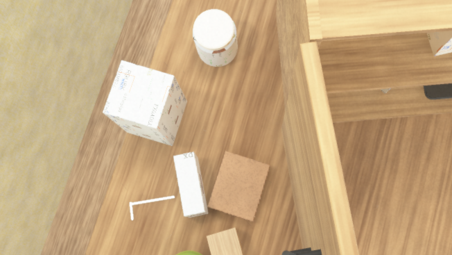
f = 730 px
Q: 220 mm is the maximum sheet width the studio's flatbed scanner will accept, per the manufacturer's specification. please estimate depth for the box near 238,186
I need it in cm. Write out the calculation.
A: True size ≈ 6.7 cm
Edge pixels: (216, 179), (261, 193)
Size in pixels = √((261 − 216)² + (193 − 179)²) = 47 px
Distance from the camera = focal length × true size / size in pixels = 730 × 6.7 / 47 = 104.1 cm
